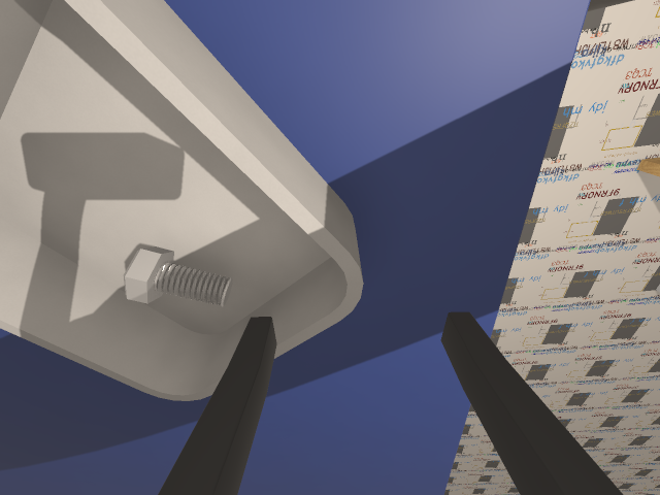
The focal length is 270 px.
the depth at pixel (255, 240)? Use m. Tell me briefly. 0.173 meters from the camera.
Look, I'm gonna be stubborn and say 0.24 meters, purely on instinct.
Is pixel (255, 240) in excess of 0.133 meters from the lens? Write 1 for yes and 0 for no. 1
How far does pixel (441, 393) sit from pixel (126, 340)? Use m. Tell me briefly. It's about 0.283 meters.
